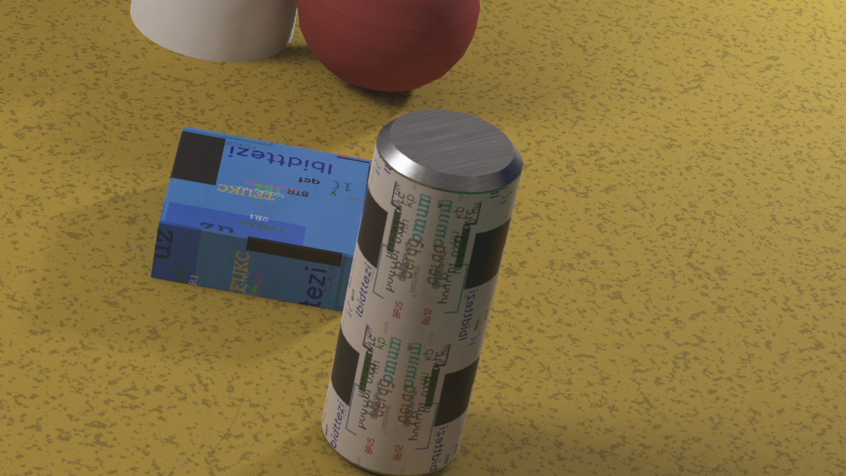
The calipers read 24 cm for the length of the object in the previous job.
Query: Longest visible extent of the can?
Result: 14 cm
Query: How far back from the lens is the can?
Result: 106.4 cm
